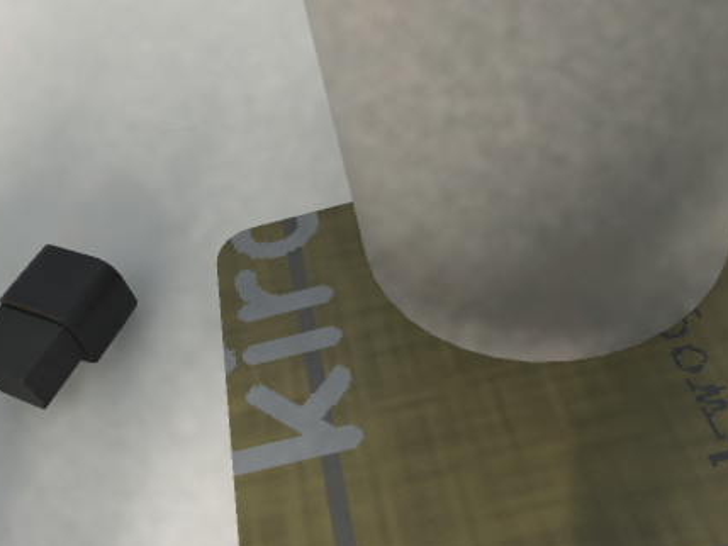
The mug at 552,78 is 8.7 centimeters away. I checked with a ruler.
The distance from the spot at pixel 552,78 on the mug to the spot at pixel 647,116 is 1.4 centimeters.
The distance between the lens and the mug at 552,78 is 8.7 centimeters.
